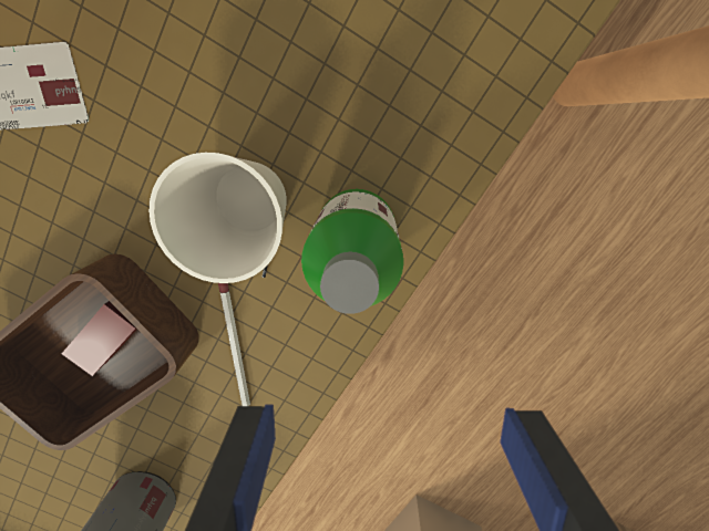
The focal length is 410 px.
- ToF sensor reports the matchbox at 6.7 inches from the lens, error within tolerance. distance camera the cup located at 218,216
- The camera sees the cup located at 218,216 at a depth of 12.5 inches.
